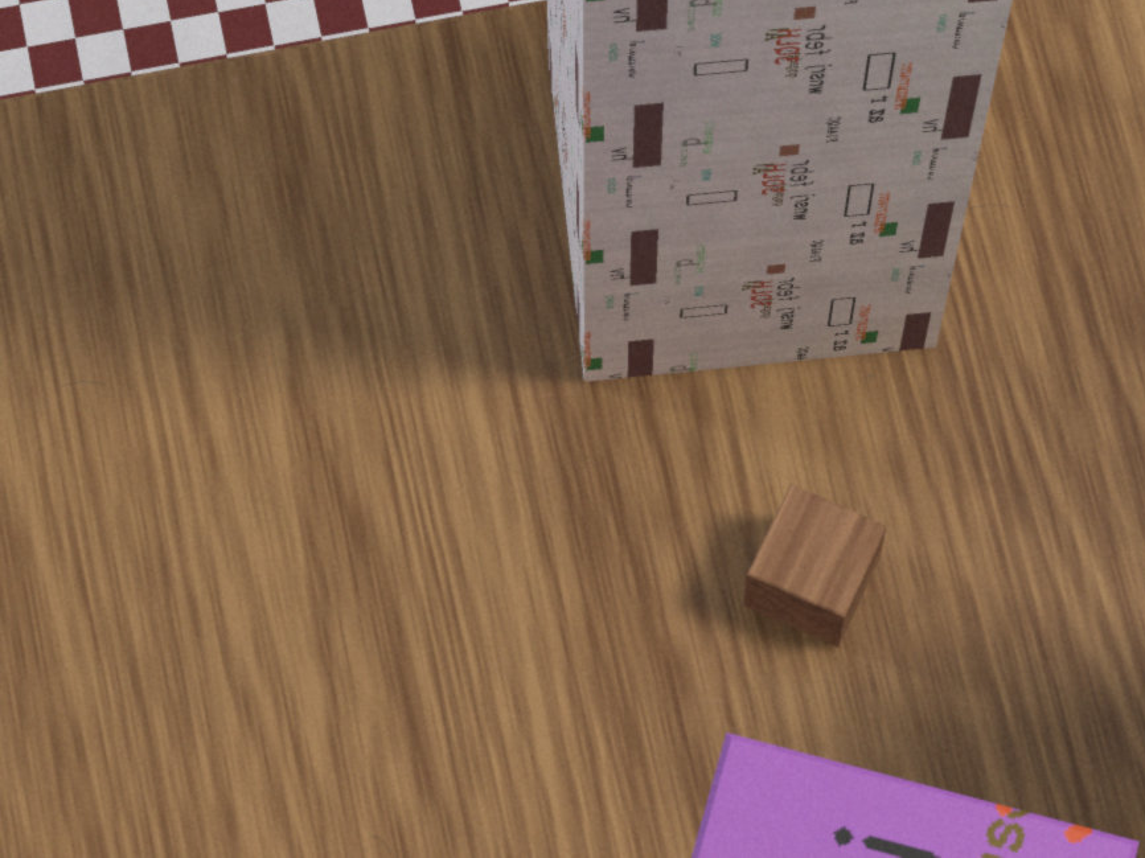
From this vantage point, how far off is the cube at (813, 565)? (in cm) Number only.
76.2

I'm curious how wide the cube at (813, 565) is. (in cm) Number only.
2.1

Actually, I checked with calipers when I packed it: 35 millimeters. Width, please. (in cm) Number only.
3.5

